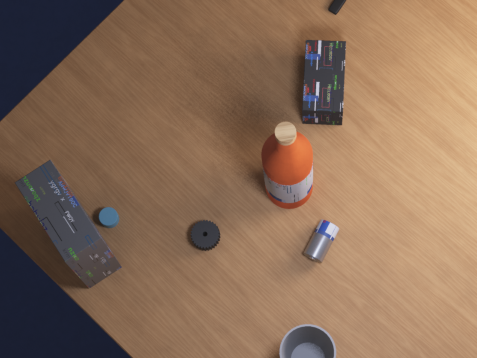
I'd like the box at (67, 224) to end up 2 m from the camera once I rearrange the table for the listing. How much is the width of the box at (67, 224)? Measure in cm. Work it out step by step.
Distance from the camera ≈ 194.3 cm
Endpoints: (49, 237), (86, 212)
Apparent size = √((86 - 49)² + (237 - 212)²) = 45 px
Focal length ≈ 1340 px
Actual size = distance from the camera · apparent size / focal length = 194.3 · 45 / 1340 = 6.5 cm
